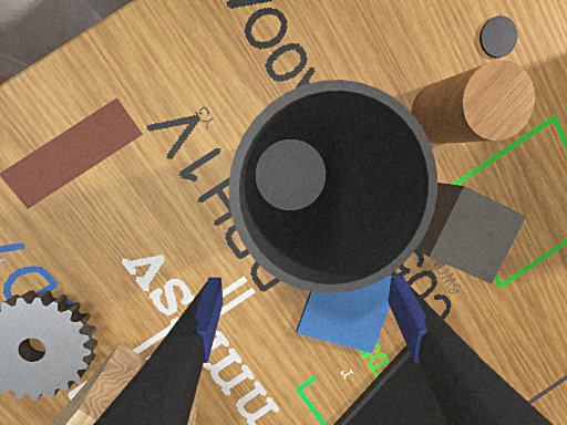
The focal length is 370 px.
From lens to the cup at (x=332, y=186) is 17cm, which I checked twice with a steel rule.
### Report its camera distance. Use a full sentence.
The depth of the cup at (x=332, y=186) is 17cm.

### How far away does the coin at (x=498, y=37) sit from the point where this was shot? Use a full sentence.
The camera sees the coin at (x=498, y=37) at a depth of 18.3cm.

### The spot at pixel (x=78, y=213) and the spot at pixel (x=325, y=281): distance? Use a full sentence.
From the spot at pixel (x=78, y=213) to the spot at pixel (x=325, y=281) it is 13cm.

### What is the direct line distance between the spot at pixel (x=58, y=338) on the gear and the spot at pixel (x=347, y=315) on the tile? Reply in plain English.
Straight-line distance, the spot at pixel (x=58, y=338) on the gear to the spot at pixel (x=347, y=315) on the tile: 14.1cm.

